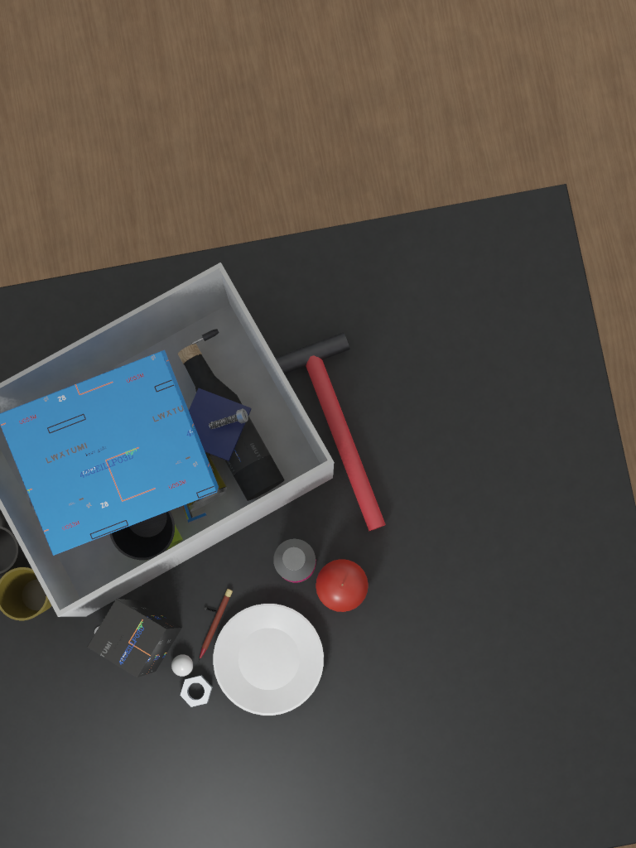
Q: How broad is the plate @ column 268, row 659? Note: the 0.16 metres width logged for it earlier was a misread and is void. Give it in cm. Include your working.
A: Distance from the camera ≈ 203.8 cm
Endpoints: (214, 659), (323, 659)
Apparent size = 323 - 214 = 109 px
Focal length ≈ 1470 px
Actual size = distance from the camera * apparent size / focal length = 203.8 * 109 / 1470 = 15.1 cm
